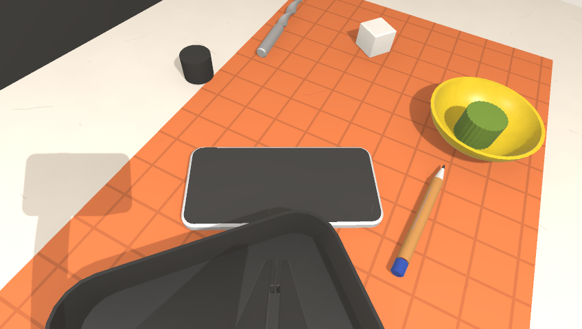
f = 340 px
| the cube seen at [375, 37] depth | 351 millimeters |
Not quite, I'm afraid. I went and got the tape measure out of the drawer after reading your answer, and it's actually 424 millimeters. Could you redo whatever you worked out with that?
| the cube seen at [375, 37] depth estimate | 424 millimeters |
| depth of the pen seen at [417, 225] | 302 millimeters |
